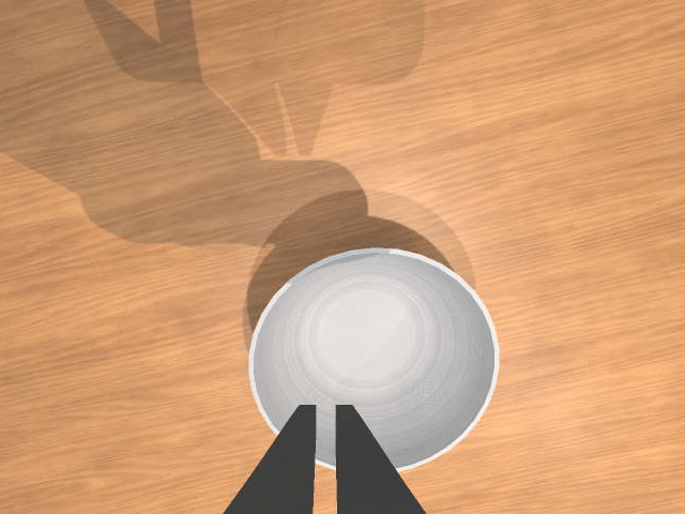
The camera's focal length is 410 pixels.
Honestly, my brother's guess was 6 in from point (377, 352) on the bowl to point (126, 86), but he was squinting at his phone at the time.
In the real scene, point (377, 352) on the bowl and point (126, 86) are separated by 10 in, point to point.
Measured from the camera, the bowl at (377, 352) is 12 in away.
